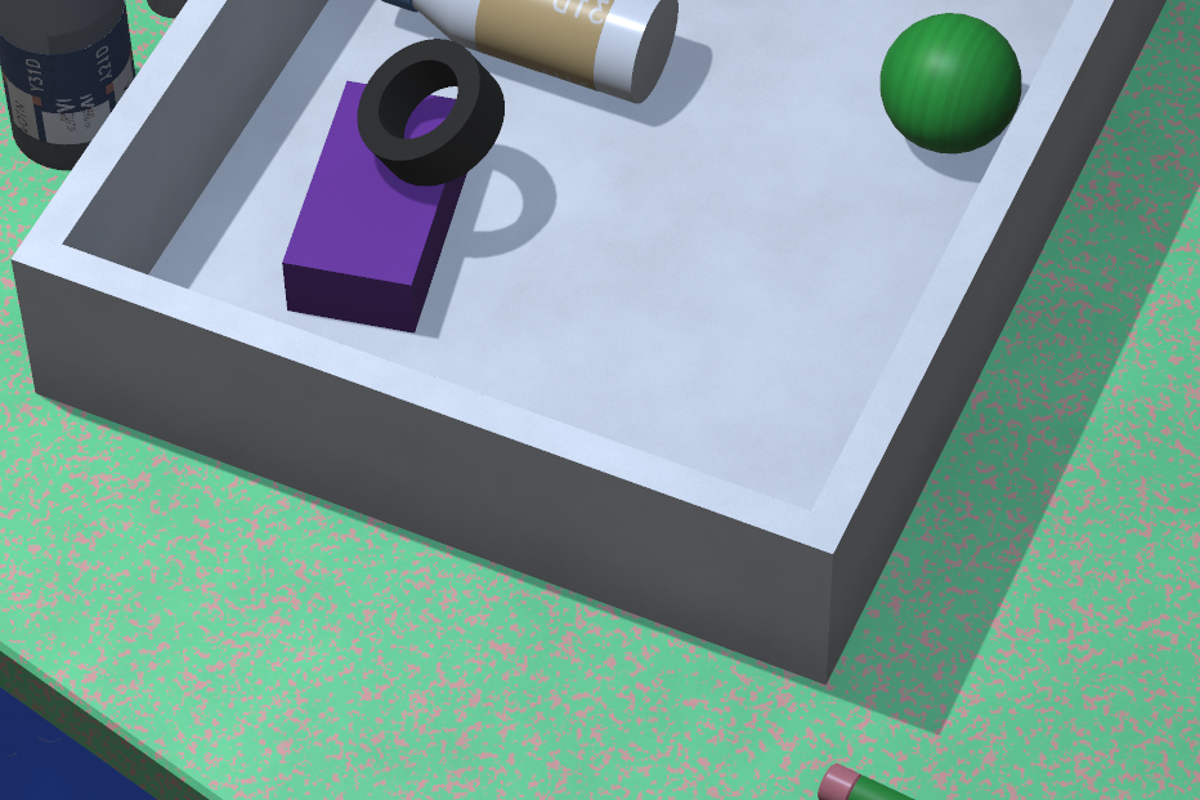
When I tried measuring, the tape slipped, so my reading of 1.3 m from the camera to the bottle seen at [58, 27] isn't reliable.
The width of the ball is 0.05 m.
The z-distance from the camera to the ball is 1.54 m.
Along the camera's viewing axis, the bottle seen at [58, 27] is 1.53 m out.
